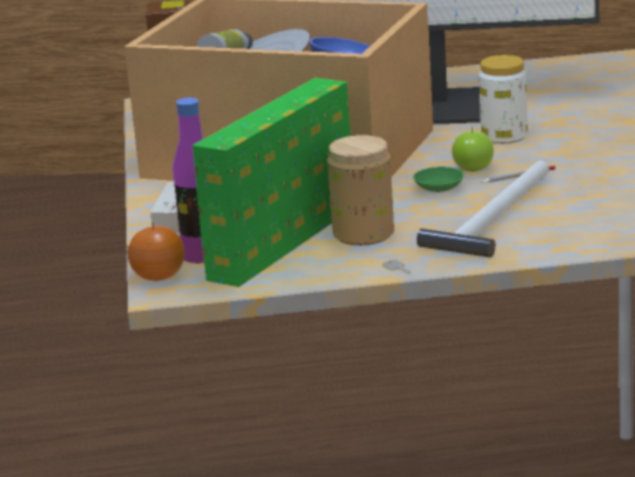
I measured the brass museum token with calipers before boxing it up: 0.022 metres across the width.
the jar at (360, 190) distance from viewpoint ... 2.45 metres
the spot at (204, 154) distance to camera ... 2.33 metres
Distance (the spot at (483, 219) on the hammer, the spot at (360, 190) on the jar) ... 0.18 metres
